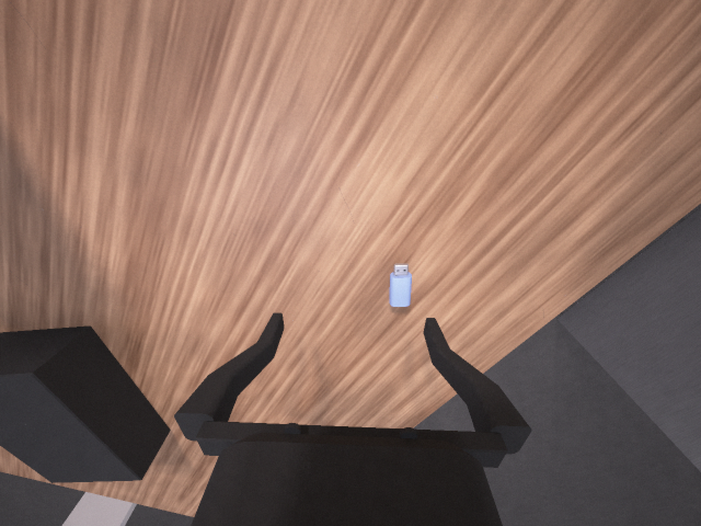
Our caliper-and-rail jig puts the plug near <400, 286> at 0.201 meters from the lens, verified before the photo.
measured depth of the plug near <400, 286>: 0.201 meters
